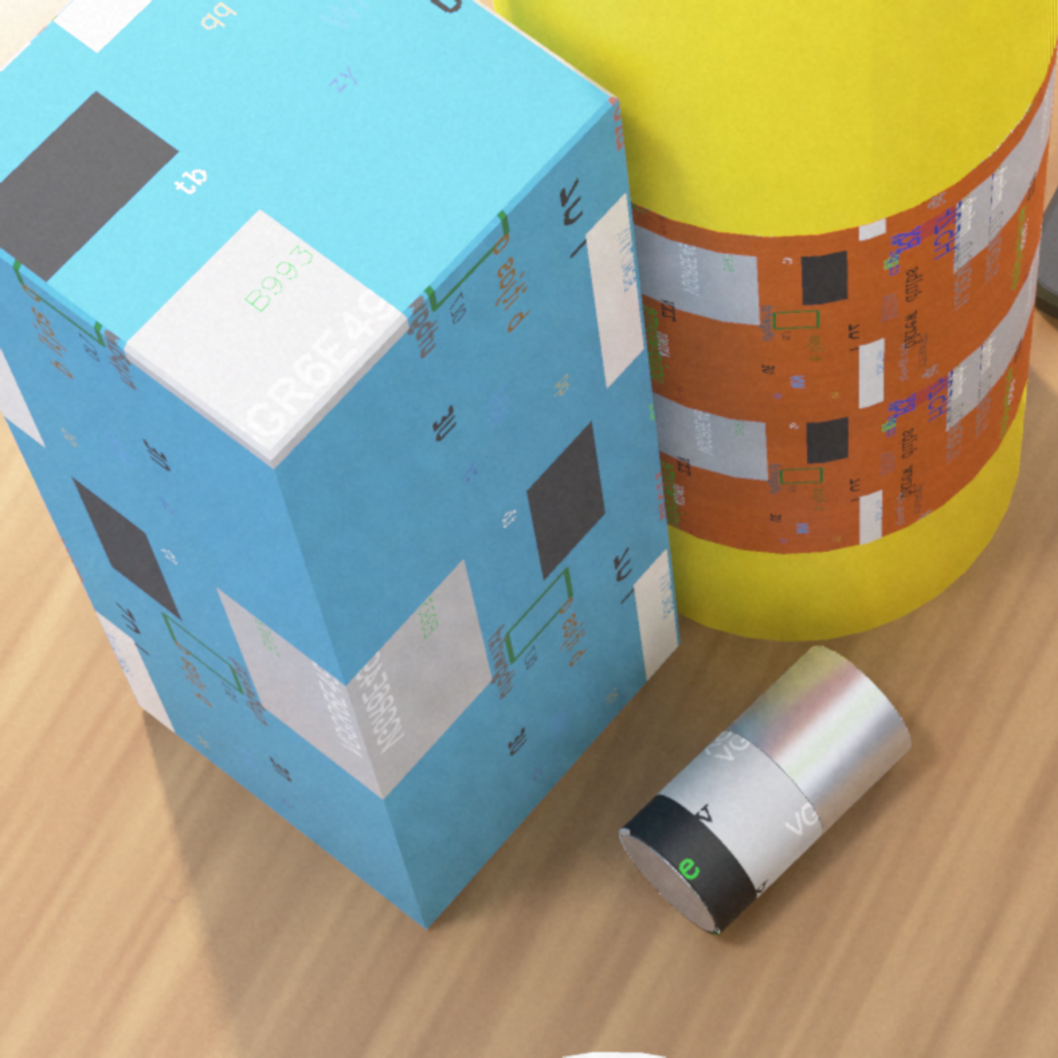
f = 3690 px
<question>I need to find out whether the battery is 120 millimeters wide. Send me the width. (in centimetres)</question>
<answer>Around 2.5 cm</answer>
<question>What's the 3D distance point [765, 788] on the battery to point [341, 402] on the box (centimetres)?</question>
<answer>Around 17.5 cm</answer>
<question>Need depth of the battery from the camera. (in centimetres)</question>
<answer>Around 65.6 cm</answer>
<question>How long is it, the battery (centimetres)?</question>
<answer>Around 5.4 cm</answer>
